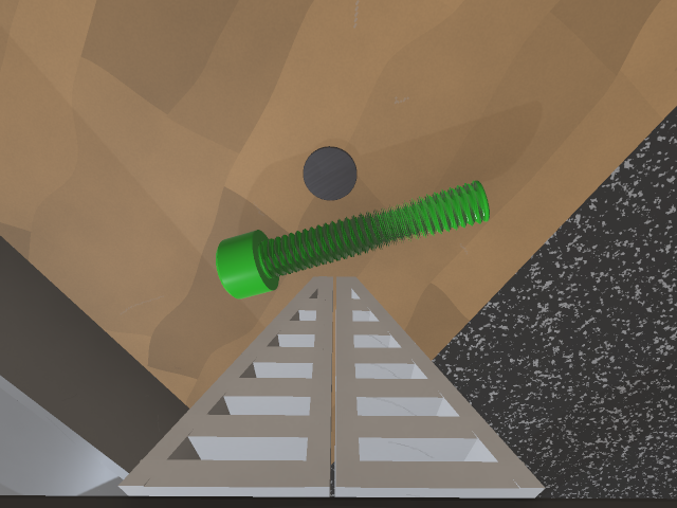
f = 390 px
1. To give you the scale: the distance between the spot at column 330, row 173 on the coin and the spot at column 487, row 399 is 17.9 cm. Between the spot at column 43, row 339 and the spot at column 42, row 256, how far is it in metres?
0.045m
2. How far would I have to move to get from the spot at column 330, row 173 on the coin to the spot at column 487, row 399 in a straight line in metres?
0.179m
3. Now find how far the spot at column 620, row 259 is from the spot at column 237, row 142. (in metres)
0.204m
